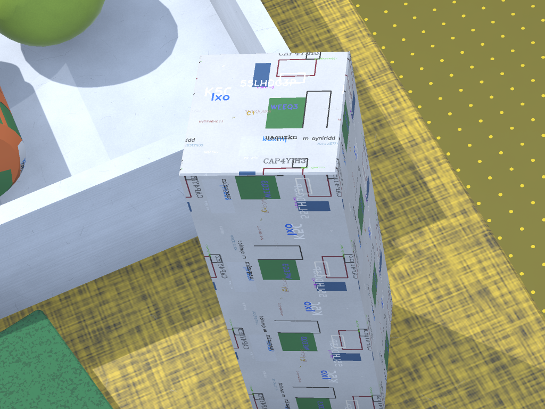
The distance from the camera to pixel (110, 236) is 0.915 m.
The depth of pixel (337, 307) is 0.778 m.
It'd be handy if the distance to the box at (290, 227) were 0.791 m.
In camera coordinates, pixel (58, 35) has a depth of 1.017 m.
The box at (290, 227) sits 0.73 m from the camera.
